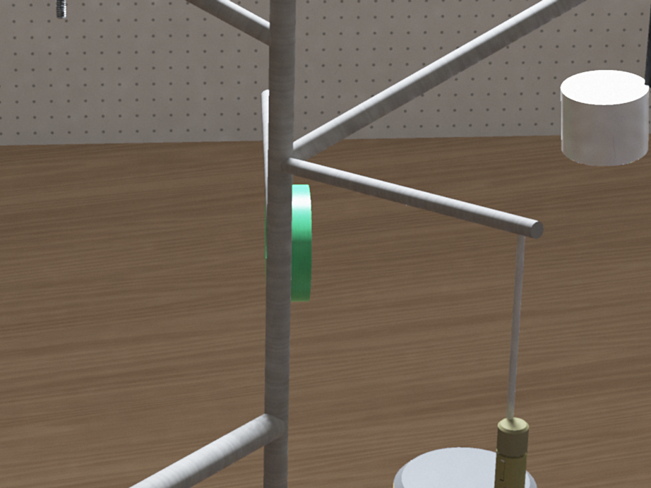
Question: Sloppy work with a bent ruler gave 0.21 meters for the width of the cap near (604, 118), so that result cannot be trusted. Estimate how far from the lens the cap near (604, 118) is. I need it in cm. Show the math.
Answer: Actual size: about 3.7 cm
Edges: (561, 118), (648, 118)
Size in pixels = 648 - 561 = 87 px
Focal length: about 2550 px
Distance = focal length * actual size / size in pixels = 2550 * 3.7 / 87 = 108.4 cm
